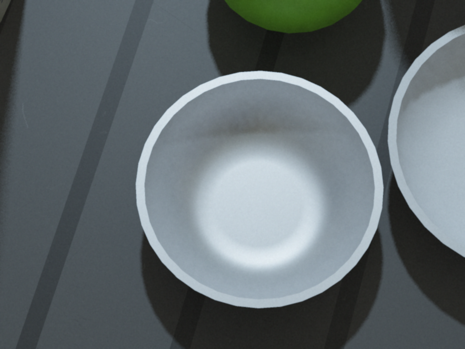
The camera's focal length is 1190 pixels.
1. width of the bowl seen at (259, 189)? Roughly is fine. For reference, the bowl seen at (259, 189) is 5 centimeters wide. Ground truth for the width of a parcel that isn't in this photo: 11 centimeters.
Using the given value, 5 centimeters.
